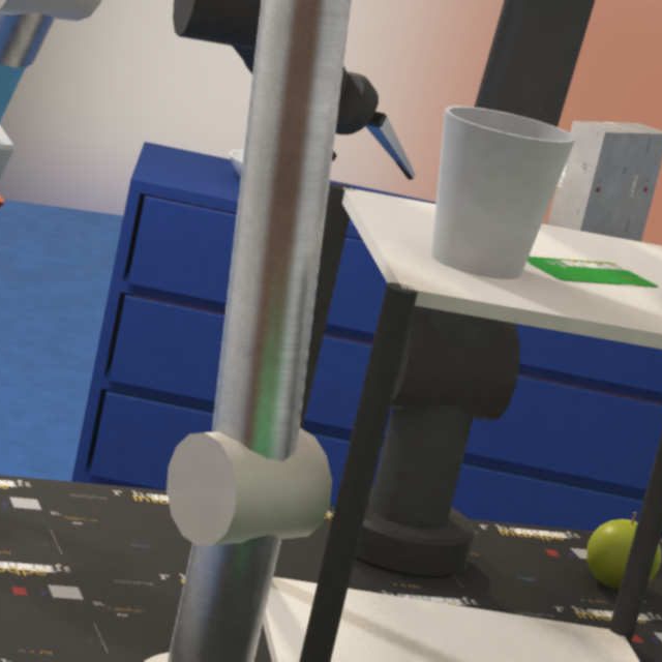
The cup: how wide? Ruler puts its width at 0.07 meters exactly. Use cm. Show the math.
Actual size ≈ 7.0 cm (as stated)
No estimate is needed, so the answer is 7.0 cm.
